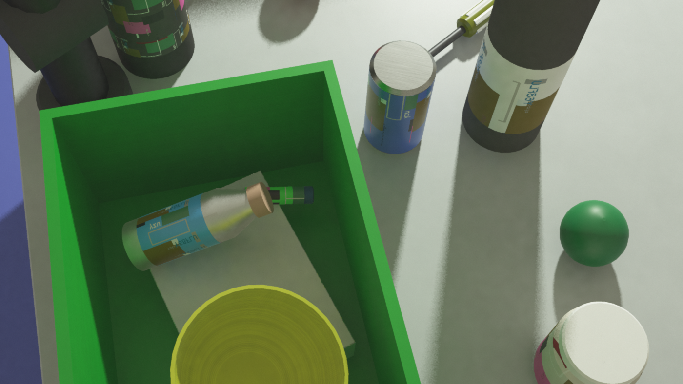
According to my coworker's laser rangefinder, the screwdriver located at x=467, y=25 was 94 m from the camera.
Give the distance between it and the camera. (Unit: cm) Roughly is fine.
94 m can't be right. It looks like about 94 centimetres.
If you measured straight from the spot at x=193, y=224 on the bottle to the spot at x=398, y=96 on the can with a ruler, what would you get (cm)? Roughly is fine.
Around 23 centimetres.
